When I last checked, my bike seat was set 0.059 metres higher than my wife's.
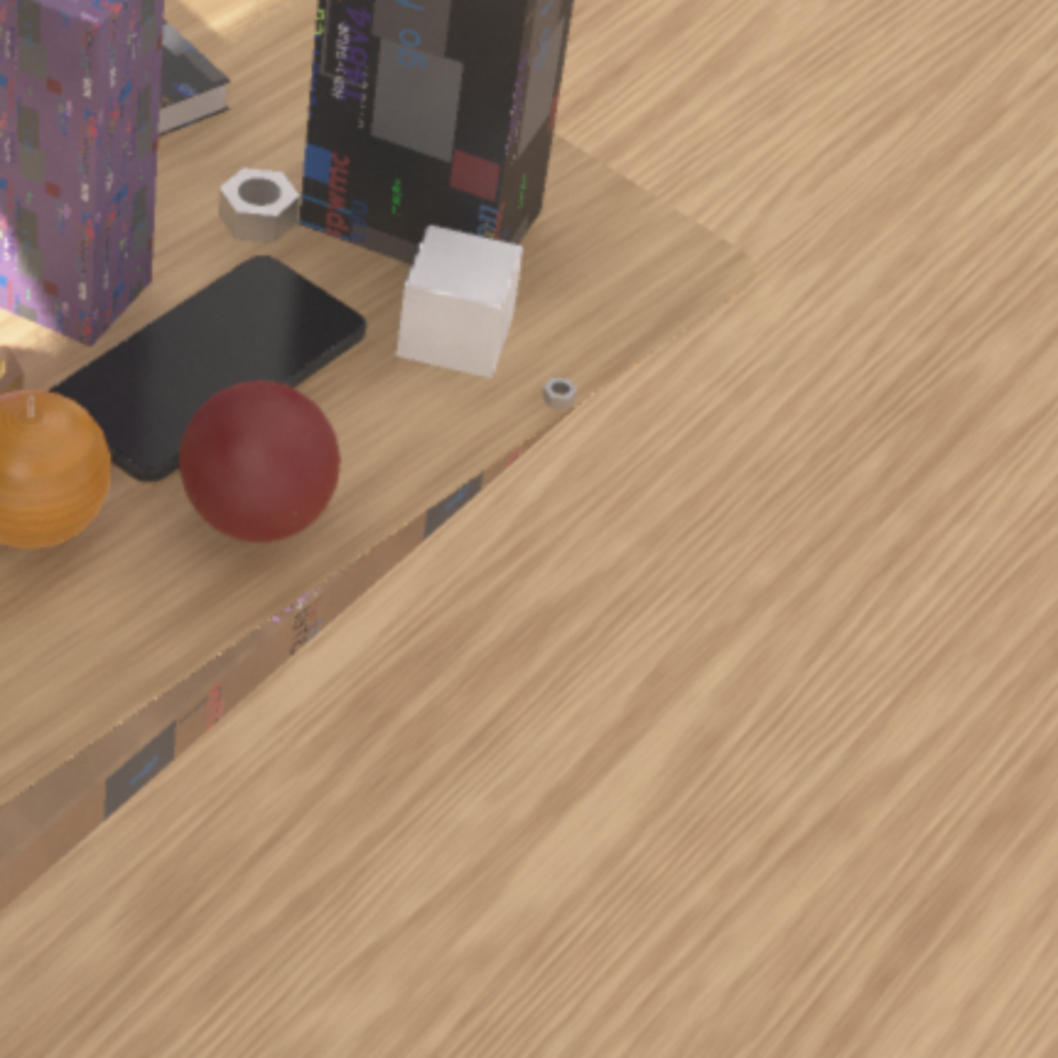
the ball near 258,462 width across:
0.06 metres
